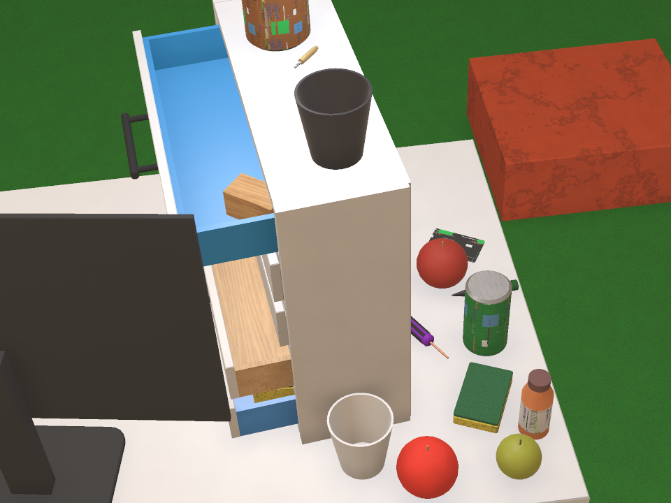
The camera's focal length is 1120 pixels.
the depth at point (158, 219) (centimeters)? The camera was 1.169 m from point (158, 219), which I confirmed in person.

116.9 cm from the camera.

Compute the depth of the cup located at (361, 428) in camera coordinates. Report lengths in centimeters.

That's 153.4 cm.

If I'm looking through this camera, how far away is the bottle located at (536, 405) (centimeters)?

That's 149.1 cm.

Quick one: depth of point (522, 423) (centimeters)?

The depth is 153.5 cm.

